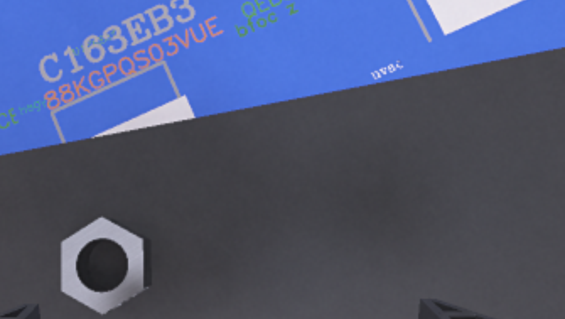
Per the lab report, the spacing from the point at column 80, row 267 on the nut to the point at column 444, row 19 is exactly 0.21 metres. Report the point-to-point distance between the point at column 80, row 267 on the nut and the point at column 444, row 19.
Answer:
0.21 metres.
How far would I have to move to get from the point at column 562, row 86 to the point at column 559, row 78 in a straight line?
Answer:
Roughly 0.004 metres.
